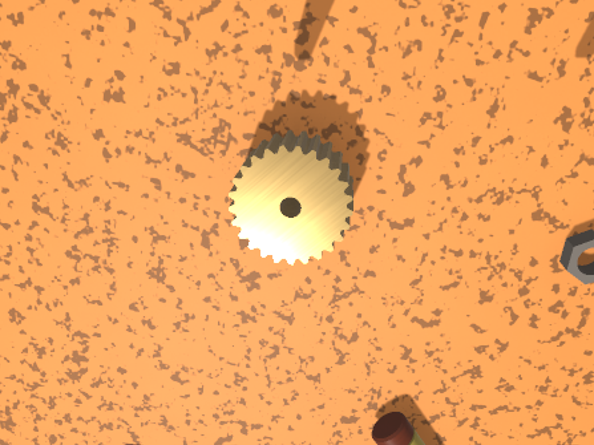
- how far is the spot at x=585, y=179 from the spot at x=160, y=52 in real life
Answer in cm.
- Going straight from the spot at x=160, y=52 to the spot at x=585, y=179 covers 15.1 cm.
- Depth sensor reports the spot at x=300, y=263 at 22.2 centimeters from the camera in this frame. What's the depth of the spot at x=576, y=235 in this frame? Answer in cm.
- The spot at x=576, y=235 sits 20.7 cm from the camera.
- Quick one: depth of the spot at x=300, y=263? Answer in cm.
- The scene depth at the spot at x=300, y=263 is 22.2 cm.
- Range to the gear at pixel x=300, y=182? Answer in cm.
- Along the camera's viewing axis, the gear at pixel x=300, y=182 is 18.7 cm out.
